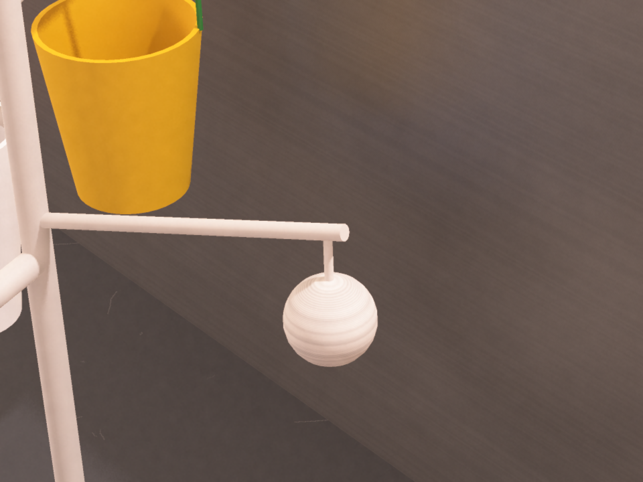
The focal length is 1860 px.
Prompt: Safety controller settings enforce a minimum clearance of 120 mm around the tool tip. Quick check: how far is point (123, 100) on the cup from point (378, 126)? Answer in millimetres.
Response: 134

